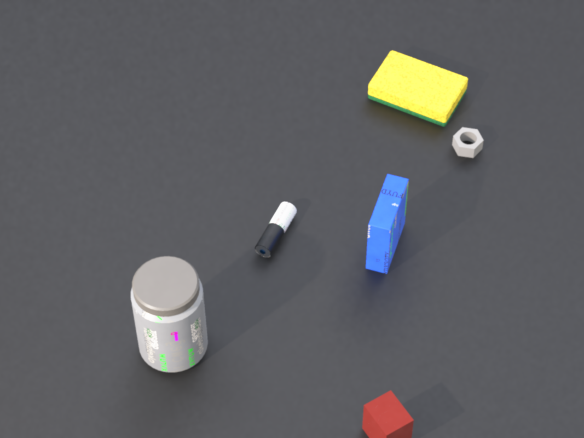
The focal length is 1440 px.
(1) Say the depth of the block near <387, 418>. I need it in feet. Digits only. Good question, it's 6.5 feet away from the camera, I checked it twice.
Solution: 6.5
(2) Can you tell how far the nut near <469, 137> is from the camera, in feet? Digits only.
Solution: 7.8
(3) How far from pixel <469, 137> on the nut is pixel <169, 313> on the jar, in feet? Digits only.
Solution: 2.1
